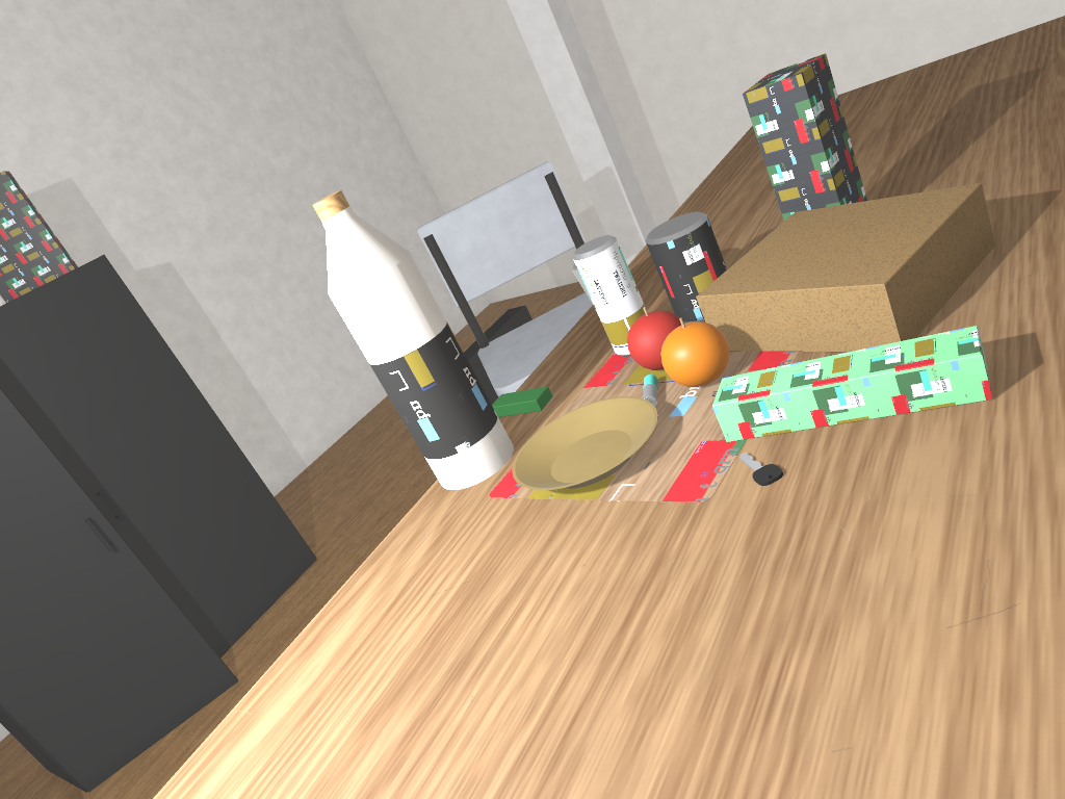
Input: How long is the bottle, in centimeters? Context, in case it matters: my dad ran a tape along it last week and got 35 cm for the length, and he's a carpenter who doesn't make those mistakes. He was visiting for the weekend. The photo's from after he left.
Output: 35 cm.
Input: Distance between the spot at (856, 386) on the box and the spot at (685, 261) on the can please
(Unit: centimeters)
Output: 36.1 cm.
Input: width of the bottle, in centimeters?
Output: 9.3 cm.
